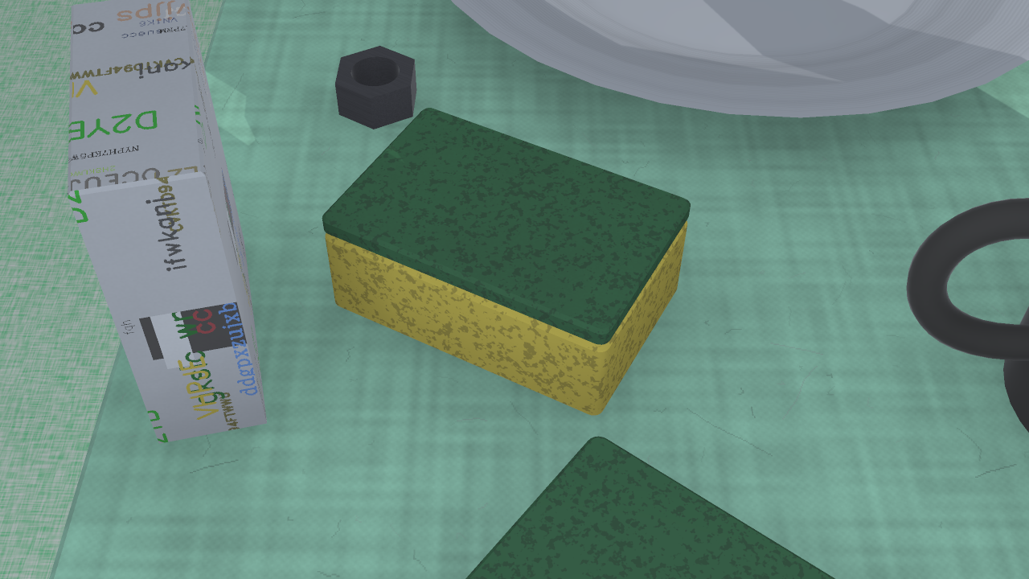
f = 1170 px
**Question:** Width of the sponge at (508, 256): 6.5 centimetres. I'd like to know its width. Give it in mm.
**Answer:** 65

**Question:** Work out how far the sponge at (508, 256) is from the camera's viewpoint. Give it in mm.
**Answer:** 309

